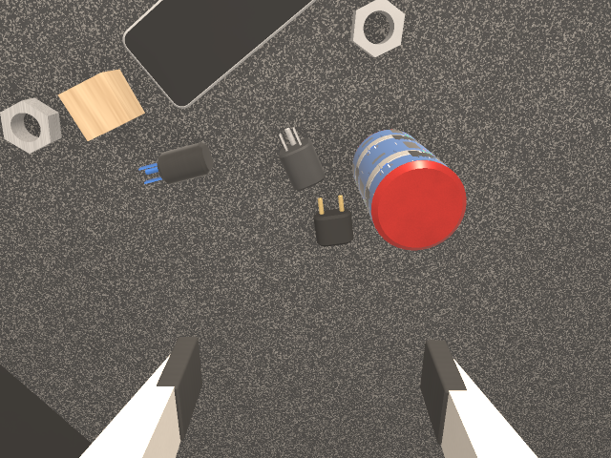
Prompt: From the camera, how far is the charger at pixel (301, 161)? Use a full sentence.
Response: The camera is separated from the charger at pixel (301, 161) by 389 millimetres.

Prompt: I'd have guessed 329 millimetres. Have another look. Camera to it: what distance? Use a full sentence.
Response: The camera sees the charger at pixel (301, 161) at a depth of 389 millimetres.

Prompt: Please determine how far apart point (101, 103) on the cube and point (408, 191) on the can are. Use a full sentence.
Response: The distance from point (101, 103) on the cube to point (408, 191) on the can is 247 millimetres.

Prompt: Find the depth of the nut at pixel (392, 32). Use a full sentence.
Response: The range from the camera to the nut at pixel (392, 32) is 370 millimetres.

